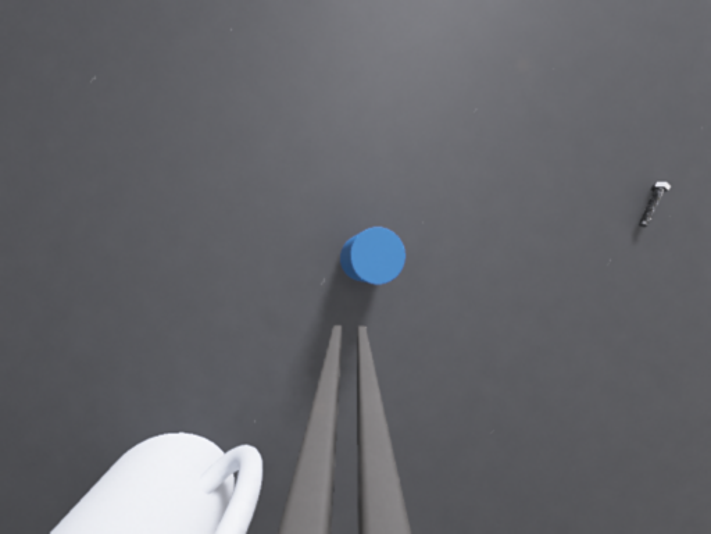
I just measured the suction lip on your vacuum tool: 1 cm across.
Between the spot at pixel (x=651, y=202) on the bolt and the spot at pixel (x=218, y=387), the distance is 36.4 cm.
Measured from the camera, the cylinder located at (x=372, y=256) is 14.3 cm away.
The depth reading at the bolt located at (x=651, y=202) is 22.7 cm.
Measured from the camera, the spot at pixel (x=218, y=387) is 16 cm away.
